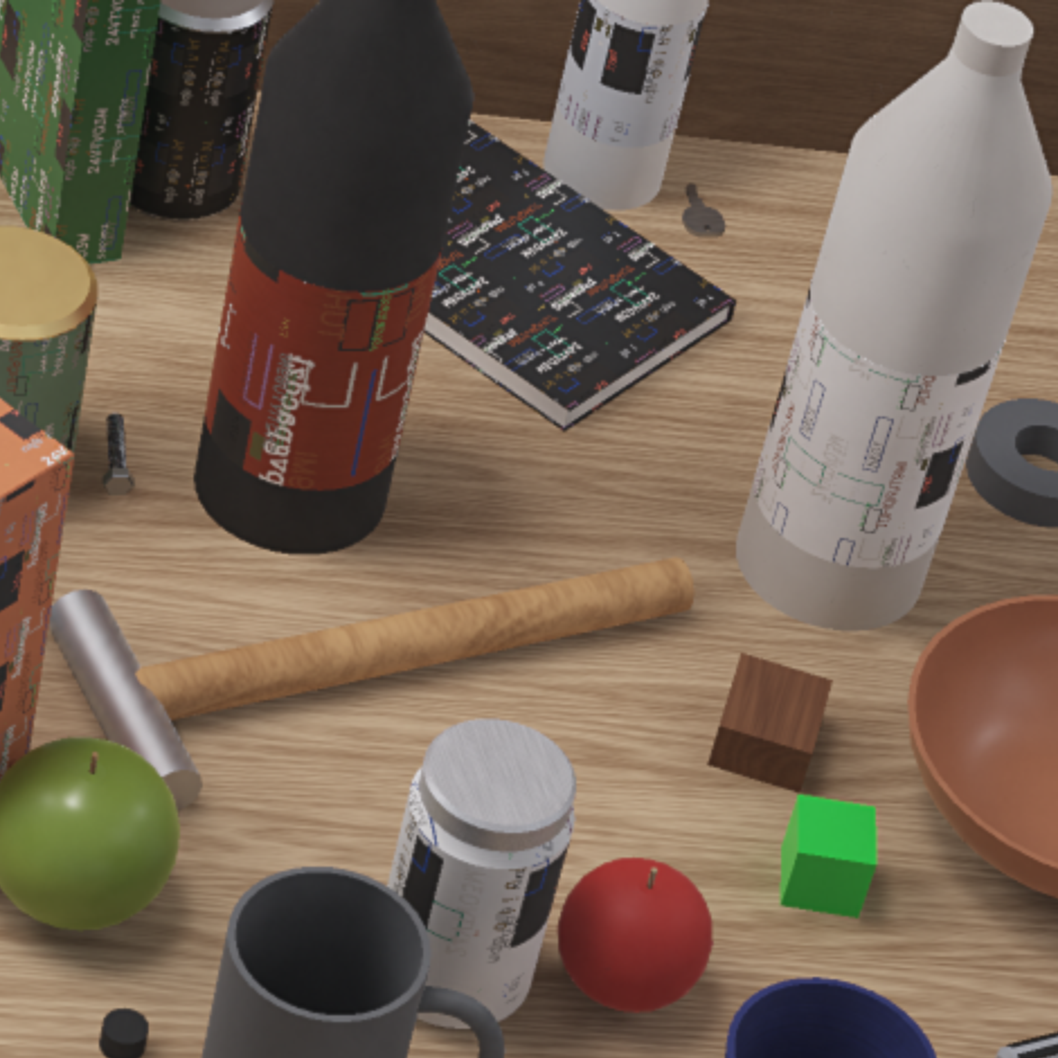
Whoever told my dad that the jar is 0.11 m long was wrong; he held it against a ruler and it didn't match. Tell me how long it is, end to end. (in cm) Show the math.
Depth ≈ 177.1 cm
Edge pixels: (442, 986), (515, 724)
Size in the image = √((515 - 442)² + (986 - 724)²) = 272 px
Focal length ≈ 4470 px
Actual size = depth · size in the image / focal length = 177.1 · 272 / 4470 = 10.8 cm
